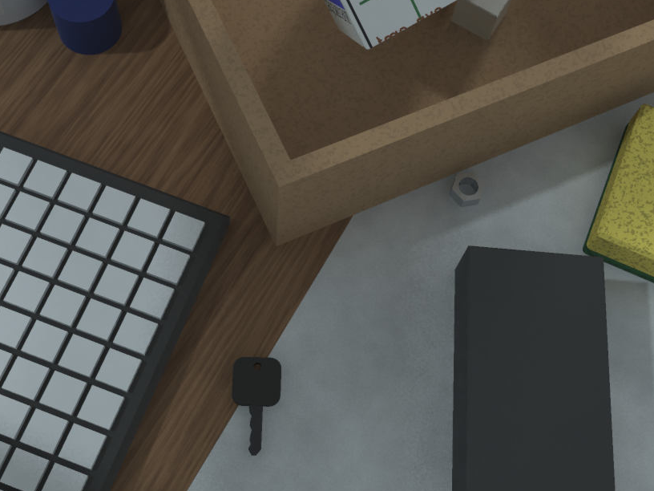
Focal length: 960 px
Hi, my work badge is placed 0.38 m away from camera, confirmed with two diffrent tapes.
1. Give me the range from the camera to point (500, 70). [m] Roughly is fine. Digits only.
0.55
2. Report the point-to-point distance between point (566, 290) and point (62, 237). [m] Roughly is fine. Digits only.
0.25
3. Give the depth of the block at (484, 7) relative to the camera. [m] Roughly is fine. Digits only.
0.53
